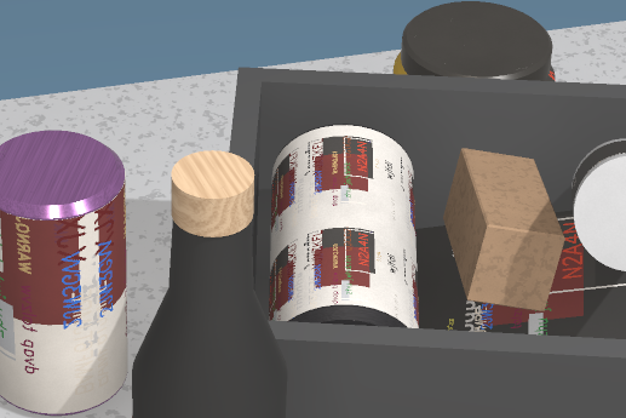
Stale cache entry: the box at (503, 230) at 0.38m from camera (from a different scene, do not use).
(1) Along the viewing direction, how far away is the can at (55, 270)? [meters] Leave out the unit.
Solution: 0.995
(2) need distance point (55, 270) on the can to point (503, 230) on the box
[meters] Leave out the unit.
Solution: 0.197
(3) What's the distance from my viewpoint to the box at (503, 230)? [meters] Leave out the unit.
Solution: 0.967
